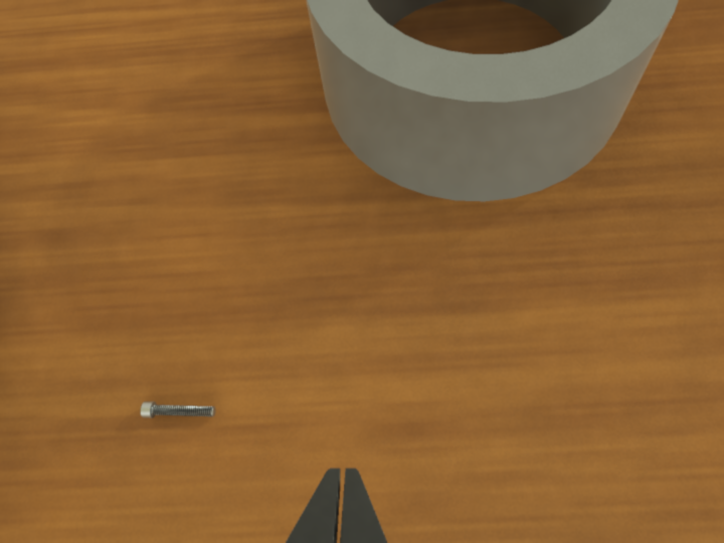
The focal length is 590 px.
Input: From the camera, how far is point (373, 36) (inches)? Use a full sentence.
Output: The camera depth at point (373, 36) is 6.3 inches.
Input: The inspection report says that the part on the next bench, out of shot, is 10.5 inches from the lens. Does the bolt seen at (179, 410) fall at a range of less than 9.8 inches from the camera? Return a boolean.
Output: true
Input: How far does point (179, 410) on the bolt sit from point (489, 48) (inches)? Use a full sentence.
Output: The 3D distance between point (179, 410) on the bolt and point (489, 48) comes to 6.5 inches.
